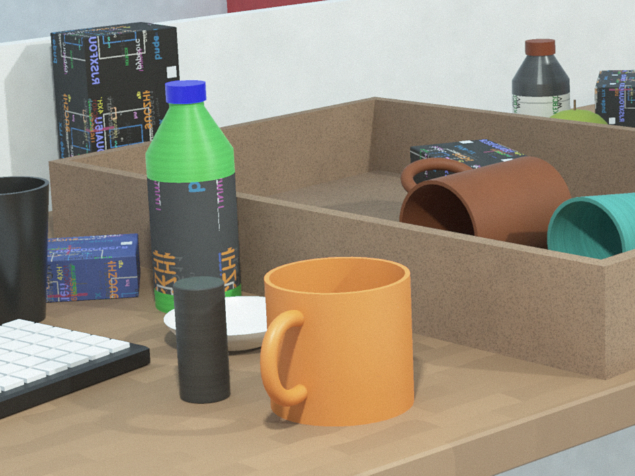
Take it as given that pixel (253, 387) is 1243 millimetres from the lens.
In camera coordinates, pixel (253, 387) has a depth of 1243 millimetres.
